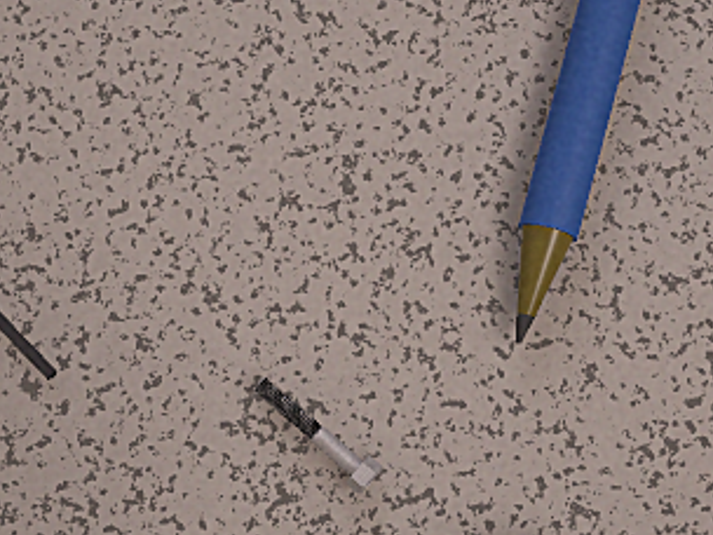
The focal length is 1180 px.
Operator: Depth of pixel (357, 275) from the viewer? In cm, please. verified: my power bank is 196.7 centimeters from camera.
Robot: 35.8
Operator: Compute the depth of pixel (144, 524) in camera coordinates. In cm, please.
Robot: 35
